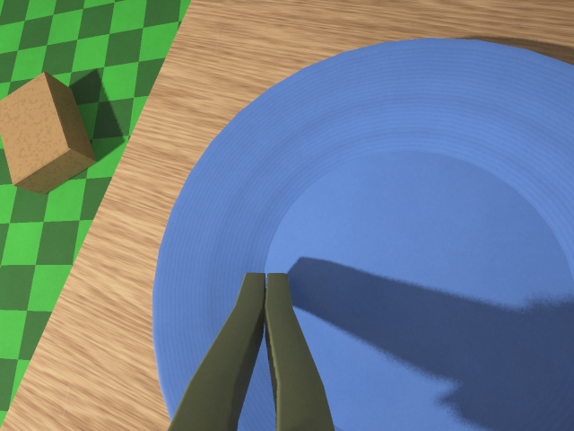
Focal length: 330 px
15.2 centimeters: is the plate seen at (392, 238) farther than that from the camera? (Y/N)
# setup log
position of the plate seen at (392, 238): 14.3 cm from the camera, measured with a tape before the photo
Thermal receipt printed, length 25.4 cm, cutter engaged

N

